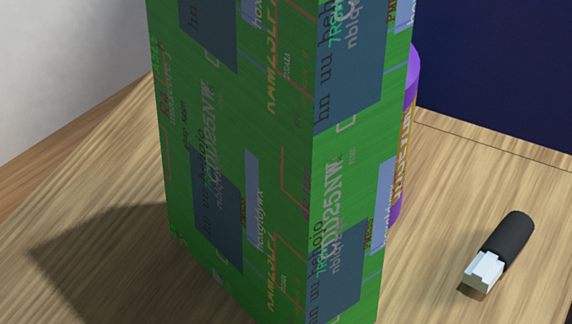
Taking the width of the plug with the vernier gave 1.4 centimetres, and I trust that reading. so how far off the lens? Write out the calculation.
True size ≈ 1.4 cm (your figure)
Edges: (485, 241), (512, 261)
Size in pixels = √((512 - 485)² + (261 - 241)²) = 34 px
Focal length ≈ 970 px
Depth = focal length × true size / size in pixels = 970 × 1.4 / 34 = 39.9 cm
